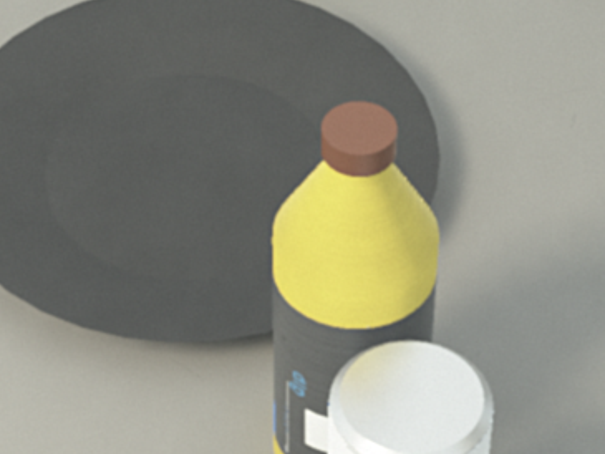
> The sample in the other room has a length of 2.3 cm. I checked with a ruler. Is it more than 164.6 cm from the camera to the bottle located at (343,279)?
nope
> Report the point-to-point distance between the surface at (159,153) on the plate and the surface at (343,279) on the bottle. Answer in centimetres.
~27.2 cm
